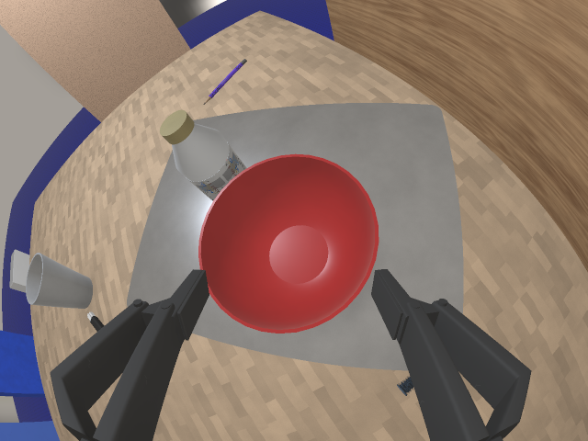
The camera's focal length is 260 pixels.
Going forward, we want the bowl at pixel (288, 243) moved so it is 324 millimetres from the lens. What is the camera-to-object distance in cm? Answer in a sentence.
Seen from the camera, the bowl at pixel (288, 243) lies at a depth of 28.3cm.
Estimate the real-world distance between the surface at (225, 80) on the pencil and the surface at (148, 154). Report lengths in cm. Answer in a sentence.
The surface at (225, 80) on the pencil and the surface at (148, 154) are 20.2cm apart.
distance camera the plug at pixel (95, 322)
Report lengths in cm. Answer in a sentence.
The range from the camera to the plug at pixel (95, 322) is 30.5cm.
